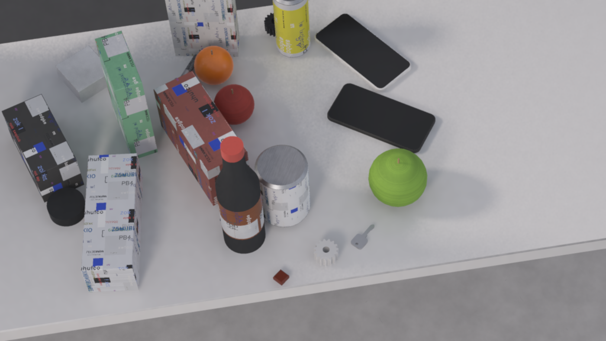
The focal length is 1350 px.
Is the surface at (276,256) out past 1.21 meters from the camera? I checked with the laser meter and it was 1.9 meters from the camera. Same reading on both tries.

Yes

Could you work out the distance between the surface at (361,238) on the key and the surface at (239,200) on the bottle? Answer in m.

Approximately 0.21 meters

